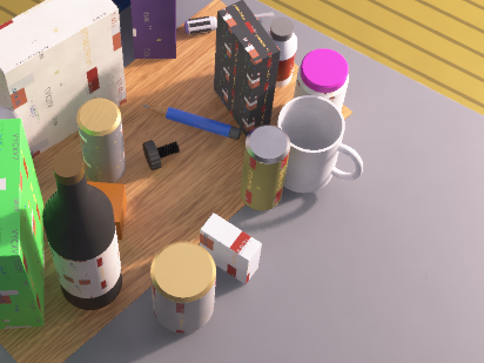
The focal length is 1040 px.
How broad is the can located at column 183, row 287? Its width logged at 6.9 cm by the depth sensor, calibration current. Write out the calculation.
Real span ≈ 6.9 cm (as stated)
So the width is 6.9 cm.
